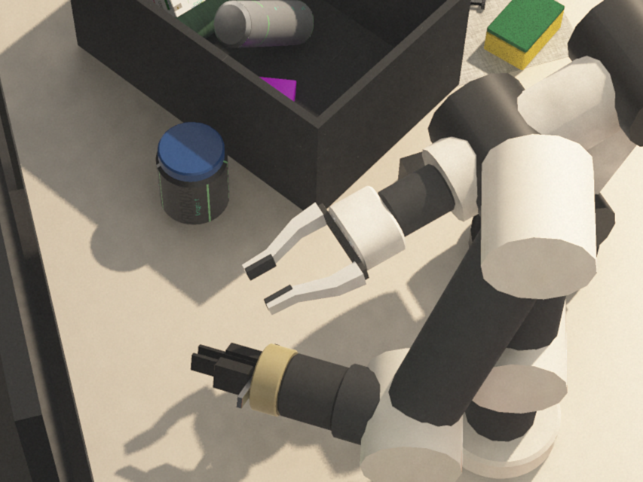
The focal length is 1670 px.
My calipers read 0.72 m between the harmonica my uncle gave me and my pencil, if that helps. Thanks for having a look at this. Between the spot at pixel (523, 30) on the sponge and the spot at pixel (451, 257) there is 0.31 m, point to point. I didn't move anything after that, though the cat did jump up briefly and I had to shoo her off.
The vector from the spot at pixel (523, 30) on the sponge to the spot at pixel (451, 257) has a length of 0.31 m.
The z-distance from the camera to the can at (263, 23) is 1.88 m.
